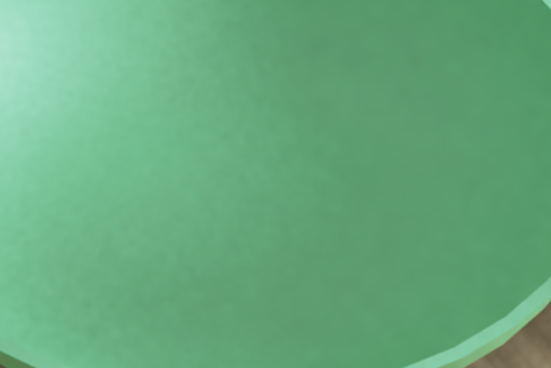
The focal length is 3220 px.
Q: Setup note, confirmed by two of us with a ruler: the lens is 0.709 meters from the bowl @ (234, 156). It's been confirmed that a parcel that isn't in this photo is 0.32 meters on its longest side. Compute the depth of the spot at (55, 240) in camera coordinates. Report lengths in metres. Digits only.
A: 0.689
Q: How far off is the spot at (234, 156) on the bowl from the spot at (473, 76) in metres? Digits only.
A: 0.055
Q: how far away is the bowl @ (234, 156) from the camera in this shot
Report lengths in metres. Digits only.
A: 0.709
